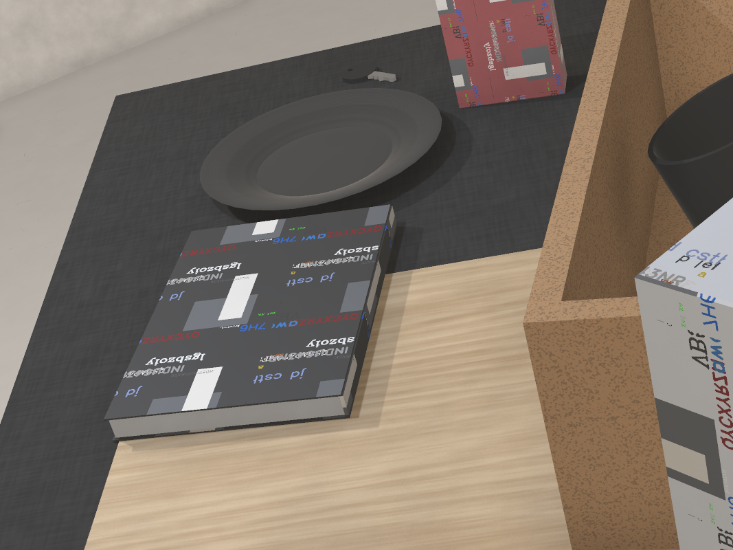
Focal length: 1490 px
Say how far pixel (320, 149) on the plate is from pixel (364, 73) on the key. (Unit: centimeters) 12 cm
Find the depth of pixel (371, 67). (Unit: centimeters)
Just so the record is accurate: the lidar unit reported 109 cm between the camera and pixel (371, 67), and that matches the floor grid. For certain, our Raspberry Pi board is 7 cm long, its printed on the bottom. 109 cm
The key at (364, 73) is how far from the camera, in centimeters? 108 cm
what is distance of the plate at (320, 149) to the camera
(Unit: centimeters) 99 cm
